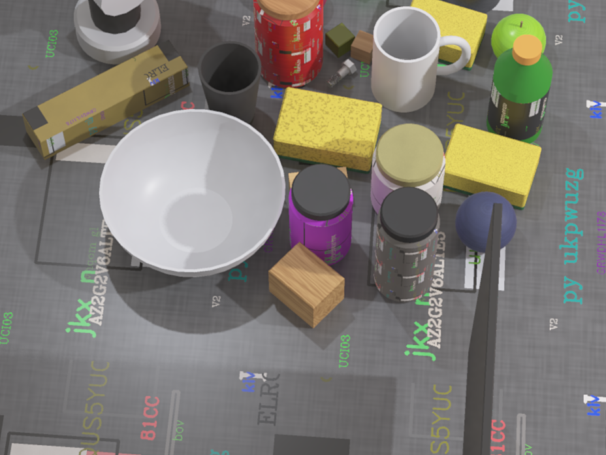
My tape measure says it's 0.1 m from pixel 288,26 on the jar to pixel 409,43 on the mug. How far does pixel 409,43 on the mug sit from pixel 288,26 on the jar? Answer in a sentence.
The vector from pixel 288,26 on the jar to pixel 409,43 on the mug has a length of 0.1 m.
